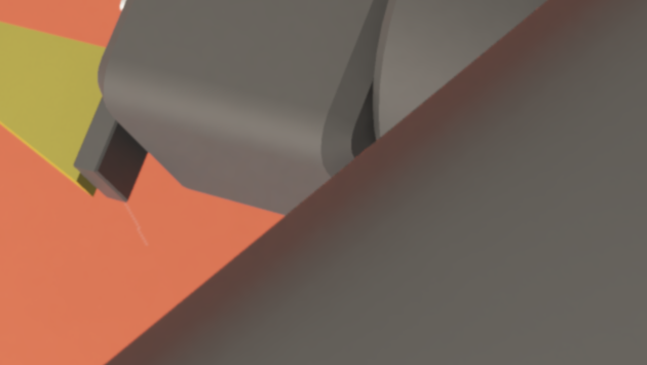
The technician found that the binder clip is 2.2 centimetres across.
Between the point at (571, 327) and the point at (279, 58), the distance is 18.8 centimetres.
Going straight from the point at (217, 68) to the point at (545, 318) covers 19.3 centimetres.
